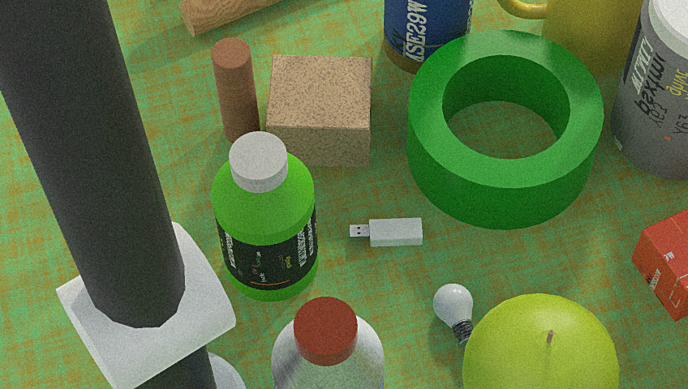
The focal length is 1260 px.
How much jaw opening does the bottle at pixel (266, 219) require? 2.1 inches
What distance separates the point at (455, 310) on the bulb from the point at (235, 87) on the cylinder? 7.2 inches
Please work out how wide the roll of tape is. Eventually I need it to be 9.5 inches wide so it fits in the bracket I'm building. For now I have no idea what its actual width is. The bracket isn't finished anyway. 4.4 inches
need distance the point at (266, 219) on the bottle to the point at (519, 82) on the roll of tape 8.3 inches
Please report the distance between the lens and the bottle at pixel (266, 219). 26.1 inches
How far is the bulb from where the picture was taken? 27.8 inches
